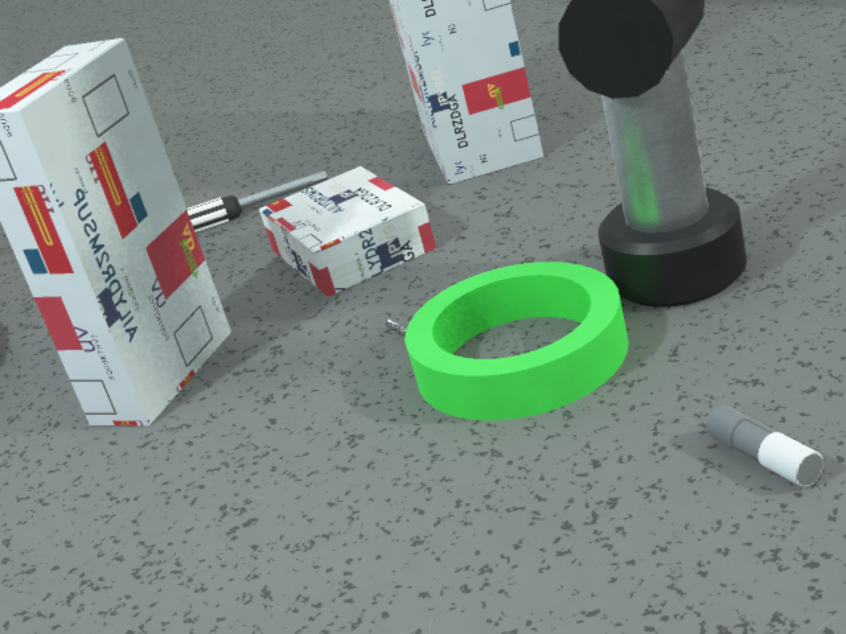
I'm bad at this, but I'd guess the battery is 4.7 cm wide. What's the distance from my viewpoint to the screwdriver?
Approximately 86.3 cm.
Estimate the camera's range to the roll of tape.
Approximately 57.3 cm.
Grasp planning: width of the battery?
Approximately 1.3 cm.
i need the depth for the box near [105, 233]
Approximately 63.1 cm.
